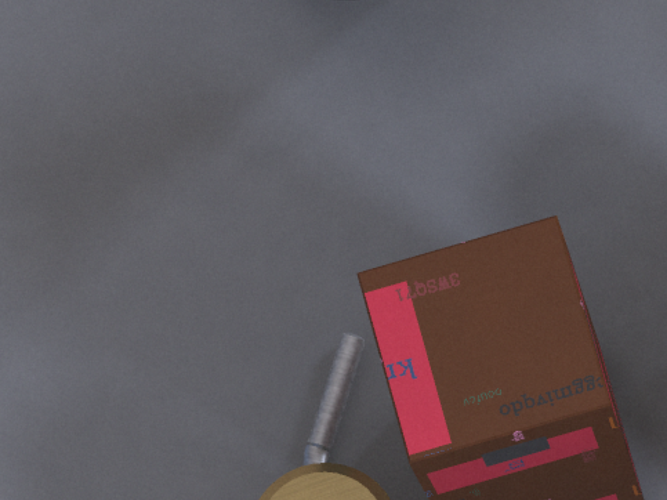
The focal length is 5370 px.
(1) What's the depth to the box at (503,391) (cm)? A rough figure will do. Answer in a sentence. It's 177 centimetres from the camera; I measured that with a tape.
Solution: Relative to the camera, the box at (503,391) sits at a depth of 177 centimetres.
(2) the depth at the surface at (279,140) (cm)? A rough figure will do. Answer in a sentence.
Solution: The surface at (279,140) has a depth from the camera of 201 centimetres.
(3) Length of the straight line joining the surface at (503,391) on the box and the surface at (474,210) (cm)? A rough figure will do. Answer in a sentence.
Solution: The 3D distance between the surface at (503,391) on the box and the surface at (474,210) comes to 23 centimetres.
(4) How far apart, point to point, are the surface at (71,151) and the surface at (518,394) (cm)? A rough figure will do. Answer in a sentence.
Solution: The distance from the surface at (71,151) to the surface at (518,394) is 31 centimetres.
